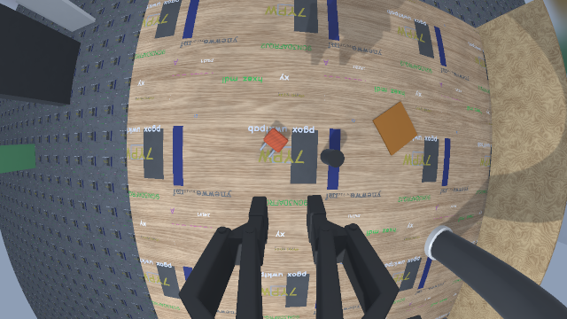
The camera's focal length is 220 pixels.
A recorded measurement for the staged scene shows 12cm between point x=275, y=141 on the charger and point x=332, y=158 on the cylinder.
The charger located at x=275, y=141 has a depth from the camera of 43.5cm.
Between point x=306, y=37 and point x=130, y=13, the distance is 202.1cm.
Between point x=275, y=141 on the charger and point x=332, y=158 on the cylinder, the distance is 12cm.
